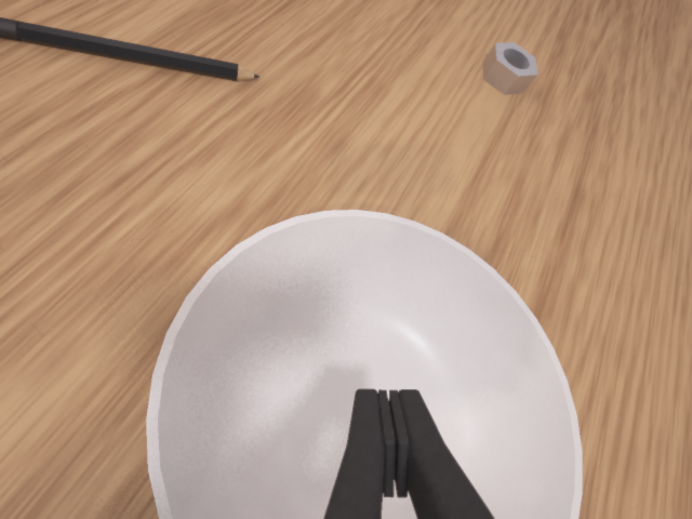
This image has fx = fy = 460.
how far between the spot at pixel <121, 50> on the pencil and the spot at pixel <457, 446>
Approximately 9.7 inches.
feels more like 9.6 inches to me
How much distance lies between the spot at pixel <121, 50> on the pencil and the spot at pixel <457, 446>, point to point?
About 9.7 inches apart.
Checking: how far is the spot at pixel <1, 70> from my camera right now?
It's 8.4 inches away.
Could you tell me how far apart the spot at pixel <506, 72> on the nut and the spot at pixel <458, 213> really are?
The distance is about 4.9 inches.
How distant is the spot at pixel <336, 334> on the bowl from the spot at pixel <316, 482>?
About 2.3 inches apart.
